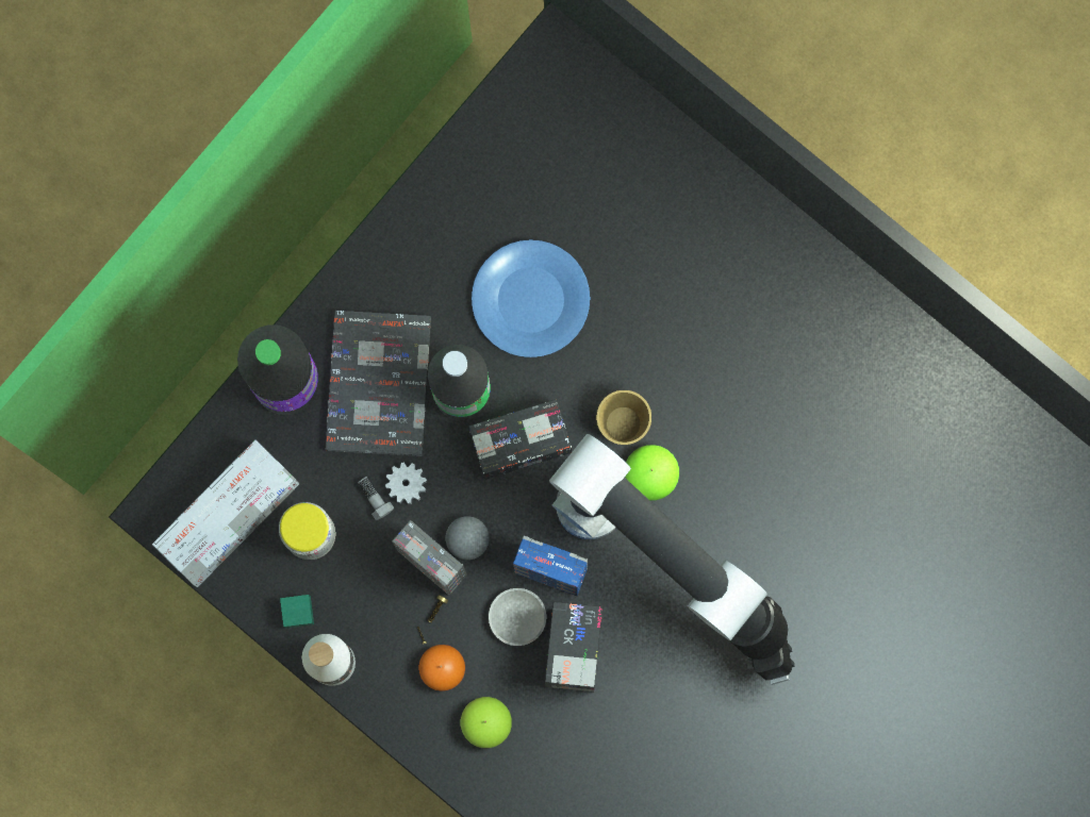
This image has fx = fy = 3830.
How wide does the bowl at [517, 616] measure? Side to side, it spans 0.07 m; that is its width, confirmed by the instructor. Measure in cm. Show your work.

Physical size ≈ 7.0 cm (your figure)
No estimate is needed, so the answer is 7.0 cm.
